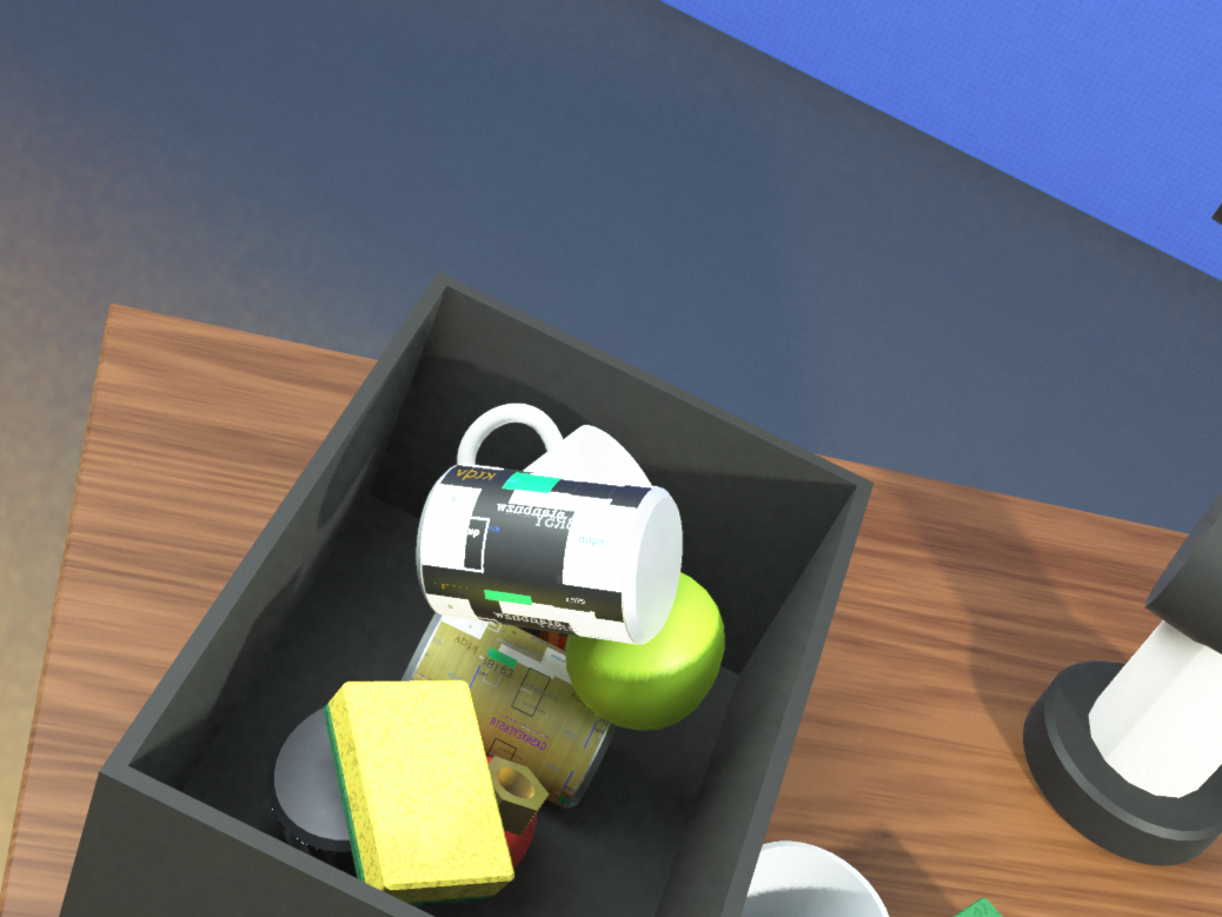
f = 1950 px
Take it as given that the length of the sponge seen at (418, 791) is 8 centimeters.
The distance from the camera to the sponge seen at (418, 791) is 68 centimeters.
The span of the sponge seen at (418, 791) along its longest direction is 8 centimeters.
